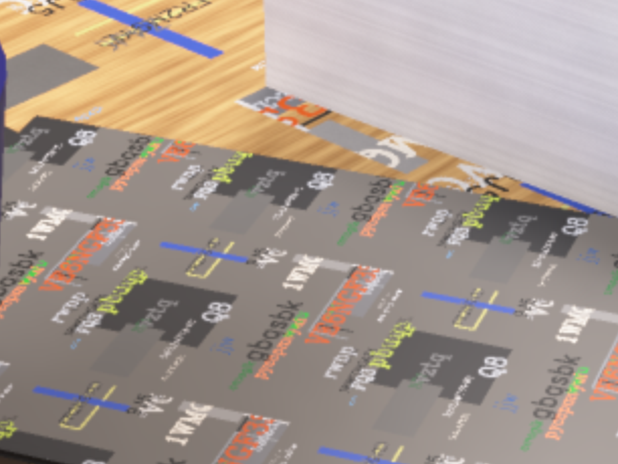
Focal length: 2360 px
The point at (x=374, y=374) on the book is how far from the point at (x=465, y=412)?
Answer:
~0.023 metres
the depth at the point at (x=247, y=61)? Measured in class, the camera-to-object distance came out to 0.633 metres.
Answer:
0.633 metres
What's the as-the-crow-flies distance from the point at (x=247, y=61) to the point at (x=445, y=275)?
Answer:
~0.14 metres
